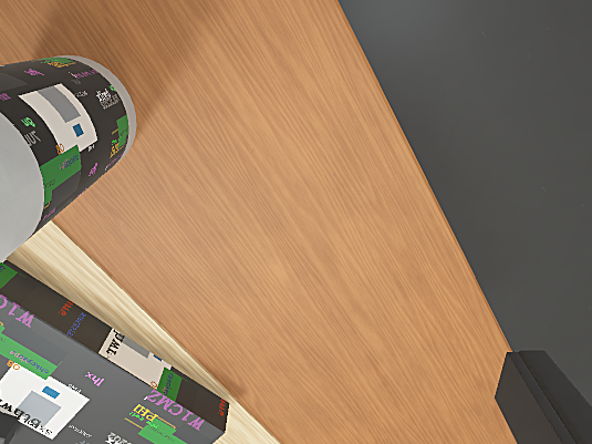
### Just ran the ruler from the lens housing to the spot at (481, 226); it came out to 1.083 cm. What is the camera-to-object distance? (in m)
Roughly 1.083m. The 1.083 cm figure must have the wrong number or unit.

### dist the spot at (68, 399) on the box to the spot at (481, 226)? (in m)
~0.971m

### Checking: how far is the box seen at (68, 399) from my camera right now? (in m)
~0.32m

